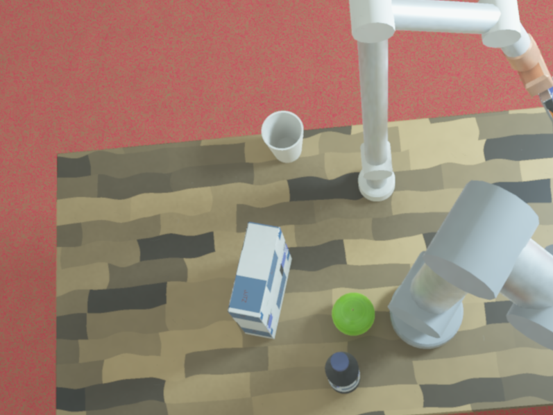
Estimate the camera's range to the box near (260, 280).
The depth is 161.4 centimetres.

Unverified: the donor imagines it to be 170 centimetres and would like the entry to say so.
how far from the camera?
The depth is 161.4 centimetres.

